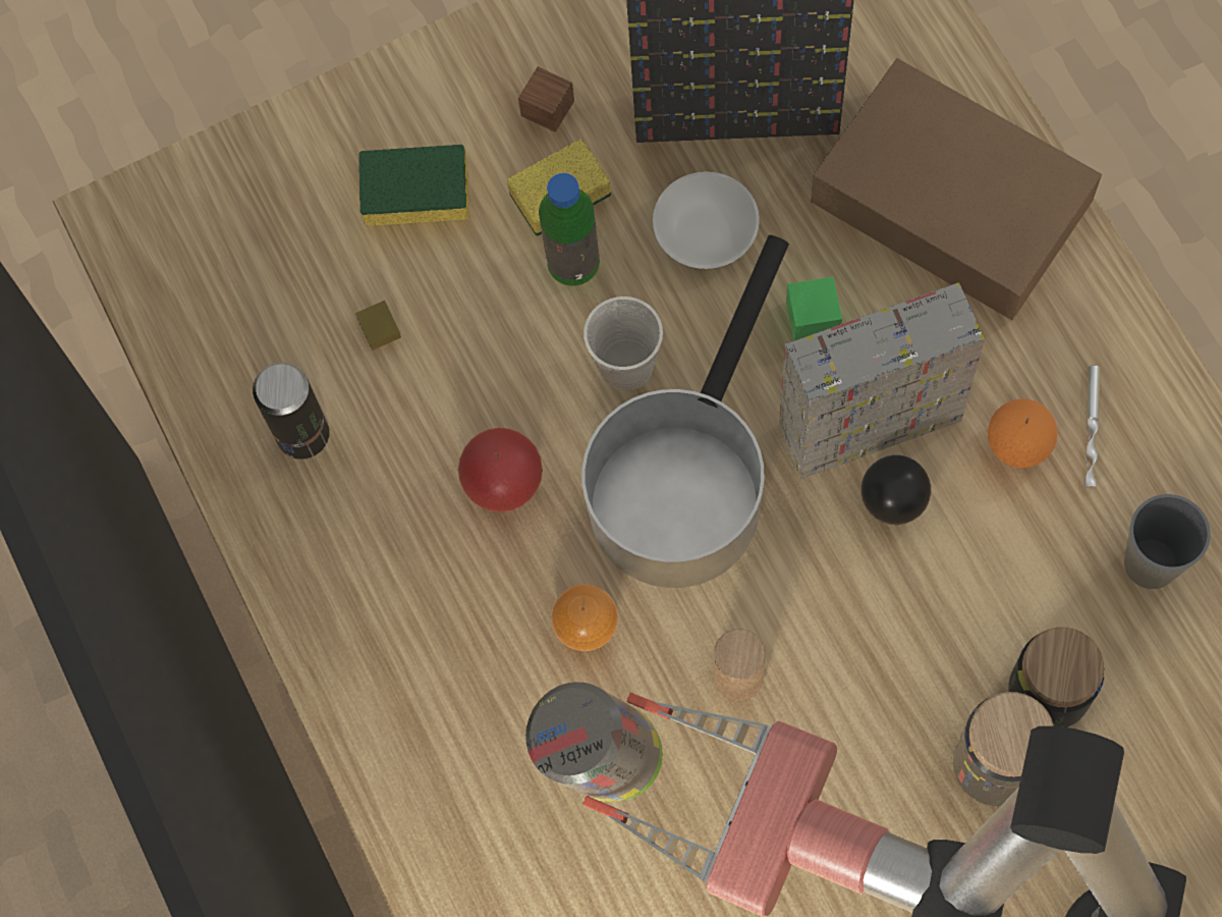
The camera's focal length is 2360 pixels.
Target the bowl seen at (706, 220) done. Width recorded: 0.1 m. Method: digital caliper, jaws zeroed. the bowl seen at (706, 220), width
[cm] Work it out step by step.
Real span ≈ 10.0 cm, as given
So the width is 10.0 cm.
